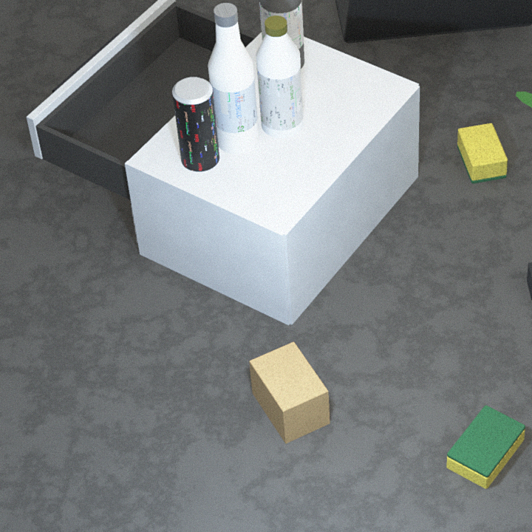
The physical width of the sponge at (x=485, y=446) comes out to 0.07 m.
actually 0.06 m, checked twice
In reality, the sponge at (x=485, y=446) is 0.06 m wide.
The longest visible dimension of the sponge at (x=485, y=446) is 0.09 m.
